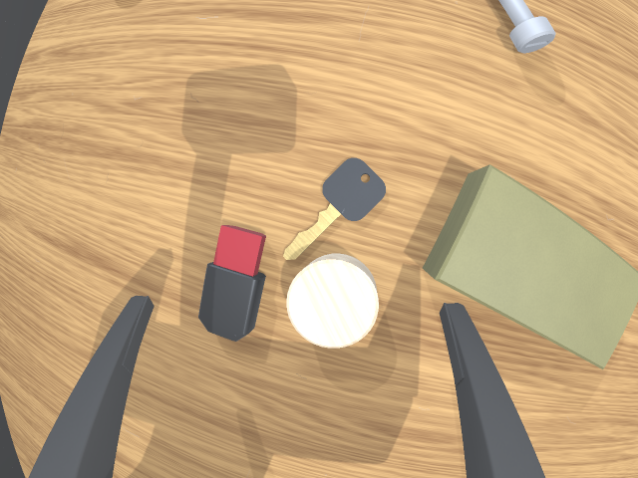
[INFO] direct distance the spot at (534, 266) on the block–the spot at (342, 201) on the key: 8.3 cm
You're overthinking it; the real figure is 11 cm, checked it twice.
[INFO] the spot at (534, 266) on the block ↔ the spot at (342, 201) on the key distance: 11 cm
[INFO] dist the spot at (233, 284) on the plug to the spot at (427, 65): 17.6 cm
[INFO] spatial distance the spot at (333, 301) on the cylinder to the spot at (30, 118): 34.1 cm
